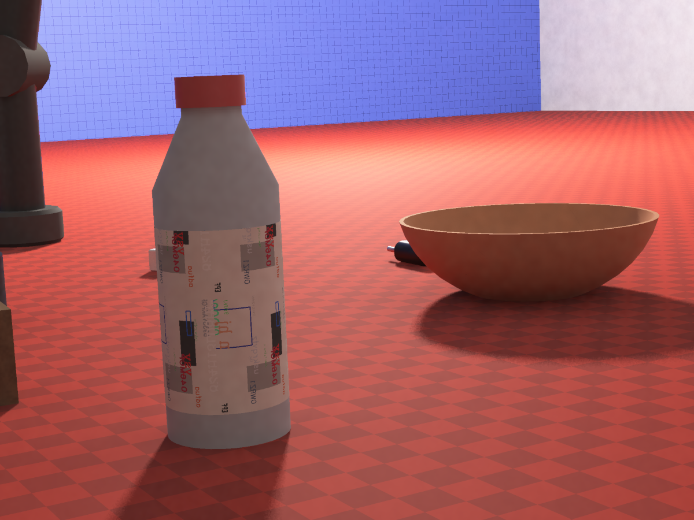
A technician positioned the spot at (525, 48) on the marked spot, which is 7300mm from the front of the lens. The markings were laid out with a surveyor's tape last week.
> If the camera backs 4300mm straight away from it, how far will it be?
11600mm
